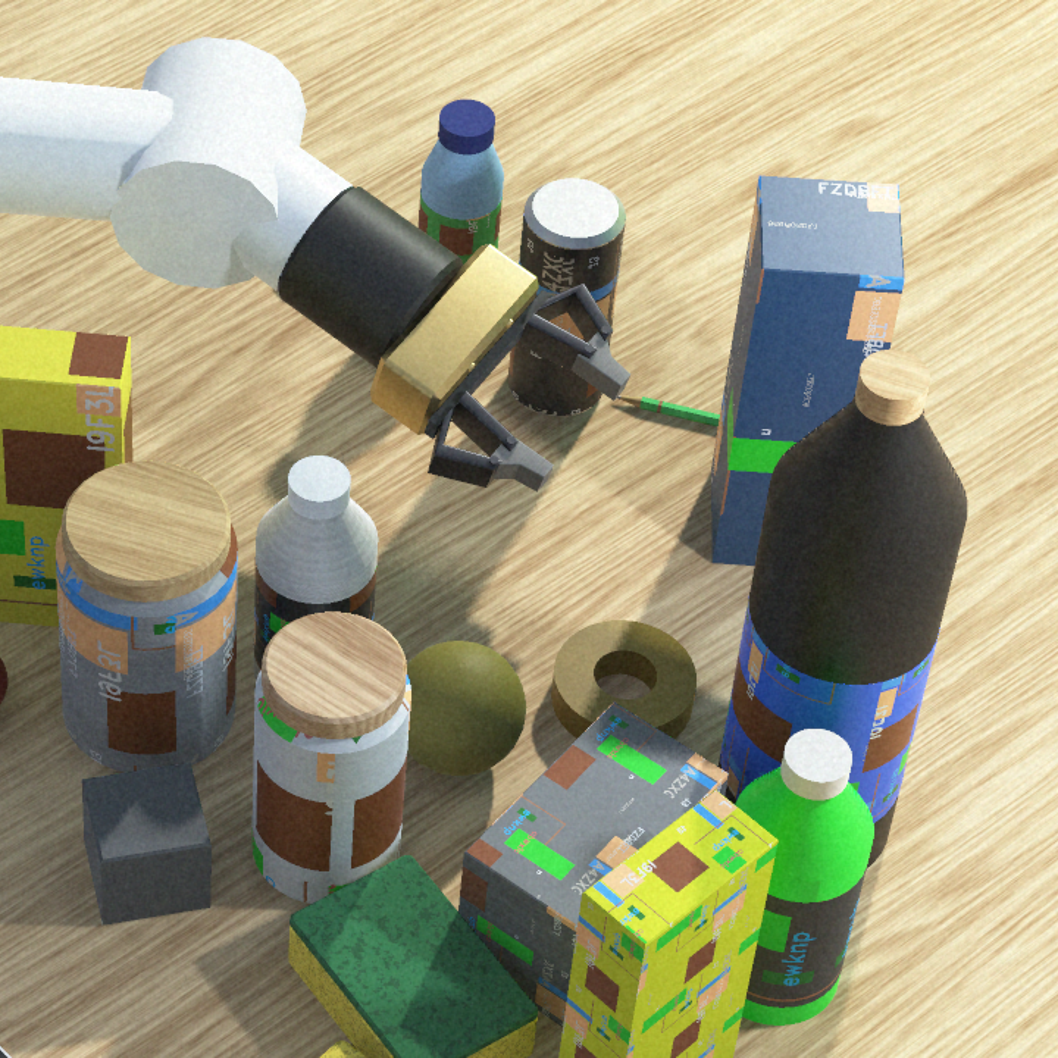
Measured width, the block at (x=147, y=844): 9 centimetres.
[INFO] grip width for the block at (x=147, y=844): 9 centimetres
